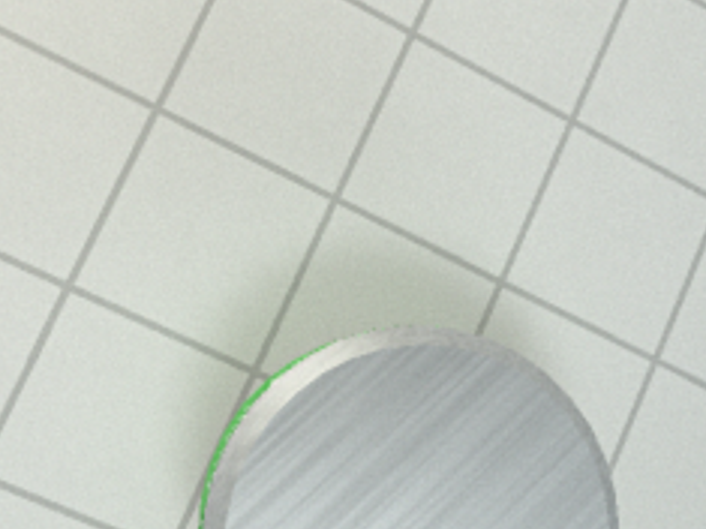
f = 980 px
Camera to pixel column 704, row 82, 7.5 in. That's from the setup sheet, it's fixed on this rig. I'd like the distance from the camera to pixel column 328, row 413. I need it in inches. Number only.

5.6

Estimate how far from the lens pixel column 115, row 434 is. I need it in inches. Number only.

6.4

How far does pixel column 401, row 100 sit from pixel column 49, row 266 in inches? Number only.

2.6

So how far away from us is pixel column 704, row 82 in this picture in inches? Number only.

7.5

